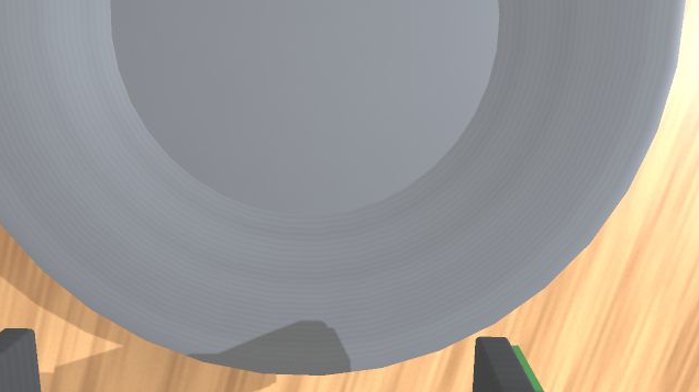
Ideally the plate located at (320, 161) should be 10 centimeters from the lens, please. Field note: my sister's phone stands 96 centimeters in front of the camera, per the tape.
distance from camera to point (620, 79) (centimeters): 15
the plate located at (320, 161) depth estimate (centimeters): 16
